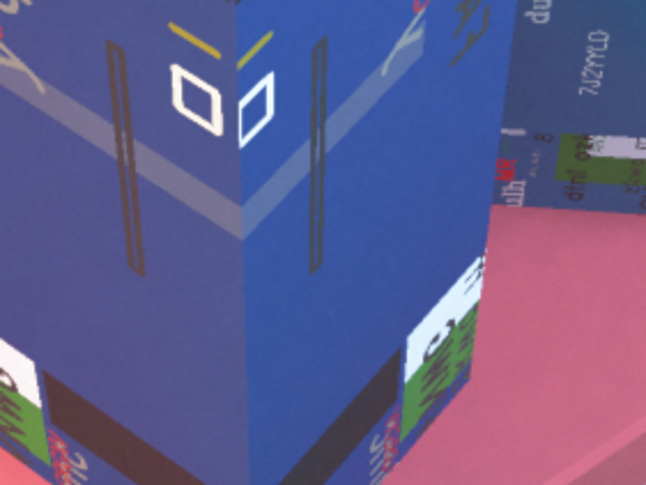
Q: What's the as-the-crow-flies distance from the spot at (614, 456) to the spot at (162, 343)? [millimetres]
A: 122
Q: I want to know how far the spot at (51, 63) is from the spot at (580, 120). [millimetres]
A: 157
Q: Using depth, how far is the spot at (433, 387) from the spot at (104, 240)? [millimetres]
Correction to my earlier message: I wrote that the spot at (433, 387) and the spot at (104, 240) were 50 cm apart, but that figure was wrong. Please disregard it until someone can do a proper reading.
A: 104
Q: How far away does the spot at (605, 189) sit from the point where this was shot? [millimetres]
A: 452
